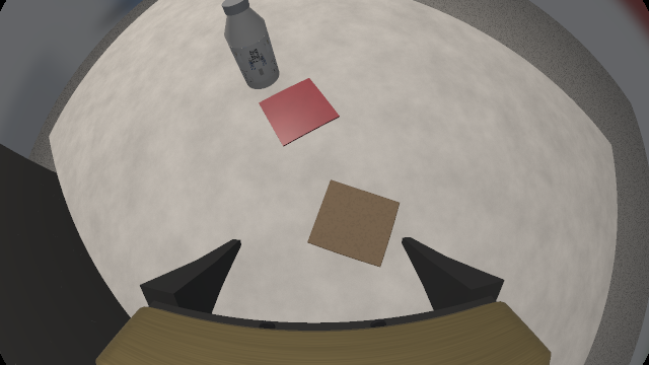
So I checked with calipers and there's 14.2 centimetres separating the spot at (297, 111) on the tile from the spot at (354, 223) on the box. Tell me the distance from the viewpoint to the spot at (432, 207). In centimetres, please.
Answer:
20.8 centimetres
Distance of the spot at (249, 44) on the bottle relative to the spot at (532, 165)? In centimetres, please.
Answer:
37.3 centimetres
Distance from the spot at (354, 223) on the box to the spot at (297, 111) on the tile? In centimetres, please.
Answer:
14.2 centimetres
